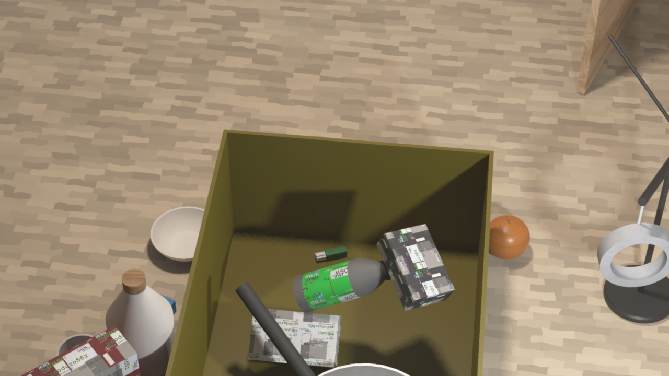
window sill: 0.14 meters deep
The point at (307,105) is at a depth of 2.52 meters.
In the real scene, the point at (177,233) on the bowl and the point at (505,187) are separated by 0.54 meters, point to point.
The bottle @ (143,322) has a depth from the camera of 1.86 meters.
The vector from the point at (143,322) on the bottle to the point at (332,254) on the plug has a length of 0.47 meters.
